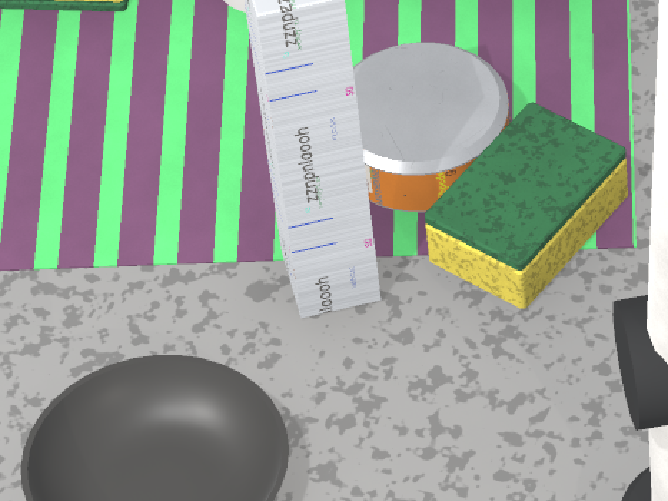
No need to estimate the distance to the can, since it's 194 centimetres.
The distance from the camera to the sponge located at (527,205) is 190 centimetres.
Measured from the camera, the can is 194 centimetres away.
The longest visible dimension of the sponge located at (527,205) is 9 centimetres.
